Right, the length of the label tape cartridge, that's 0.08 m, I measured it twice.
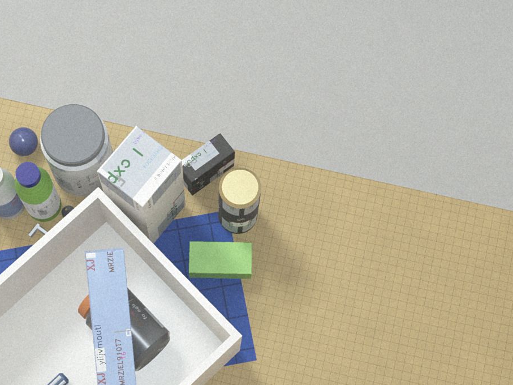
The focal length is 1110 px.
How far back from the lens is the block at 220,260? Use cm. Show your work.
Real span ~ 8.2 cm
Endpoints: (189, 259), (251, 260)
Apparent span = sqrt((251 - 189)**2 + (260 - 259)**2) = 62 px
Distance = focal length * real span / apparent span = 1110 * 8.2 / 62 = 146.8 cm
